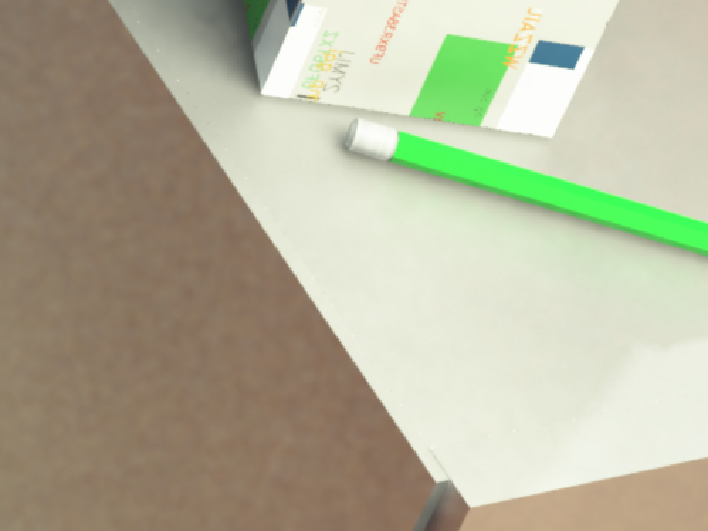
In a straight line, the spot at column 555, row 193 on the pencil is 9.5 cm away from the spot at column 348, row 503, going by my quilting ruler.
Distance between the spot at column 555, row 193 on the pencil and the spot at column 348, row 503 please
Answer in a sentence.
The stated value is 9.5 cm.
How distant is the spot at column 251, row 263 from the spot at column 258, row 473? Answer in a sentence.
It comes to 4.9 cm.
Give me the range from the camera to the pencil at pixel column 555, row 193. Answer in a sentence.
That's 120.7 cm.
